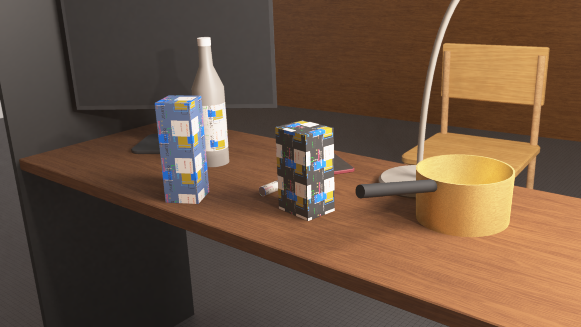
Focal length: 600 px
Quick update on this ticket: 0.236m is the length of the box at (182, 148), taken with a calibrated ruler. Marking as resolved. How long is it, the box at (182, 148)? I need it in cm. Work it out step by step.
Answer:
Physical size = 23.6 cm (as stated)
Answer: 23.6 cm
